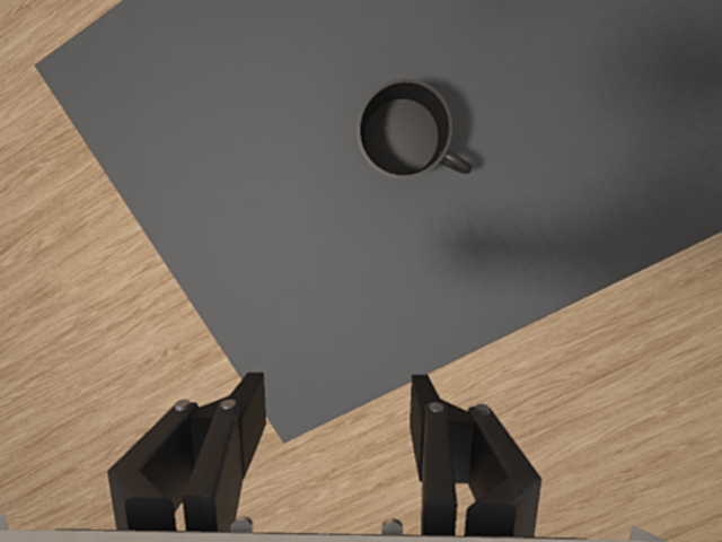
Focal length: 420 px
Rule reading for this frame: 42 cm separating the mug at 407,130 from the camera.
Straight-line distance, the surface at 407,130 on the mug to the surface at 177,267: 28.7 cm.
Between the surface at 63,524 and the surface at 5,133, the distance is 116.1 cm.
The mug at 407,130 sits 42 cm from the camera.
